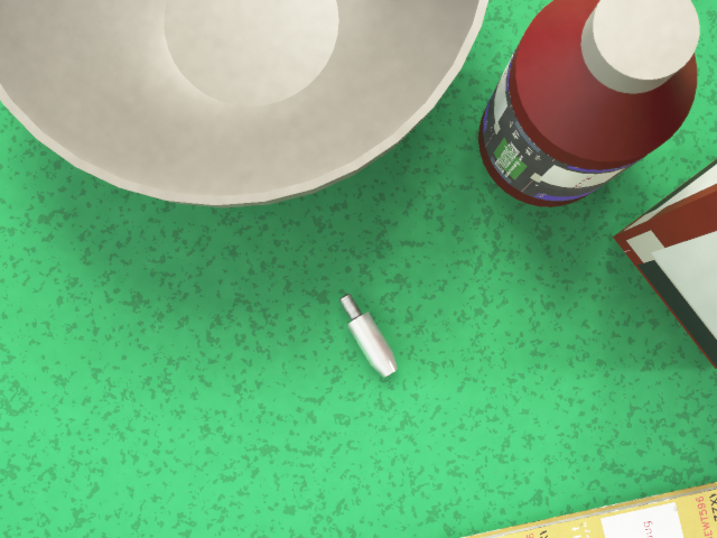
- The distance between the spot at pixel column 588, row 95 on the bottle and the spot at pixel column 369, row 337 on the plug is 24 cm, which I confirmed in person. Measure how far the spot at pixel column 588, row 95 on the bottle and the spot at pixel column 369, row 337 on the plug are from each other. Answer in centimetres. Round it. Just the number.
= 24
